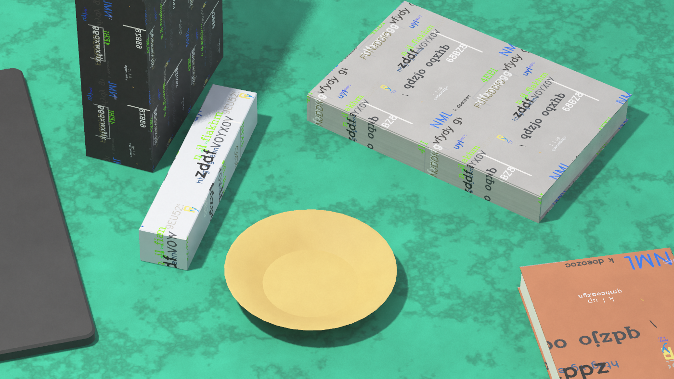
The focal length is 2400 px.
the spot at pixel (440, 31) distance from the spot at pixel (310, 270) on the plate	0.31m
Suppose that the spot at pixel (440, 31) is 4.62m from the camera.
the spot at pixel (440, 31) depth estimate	4.62m
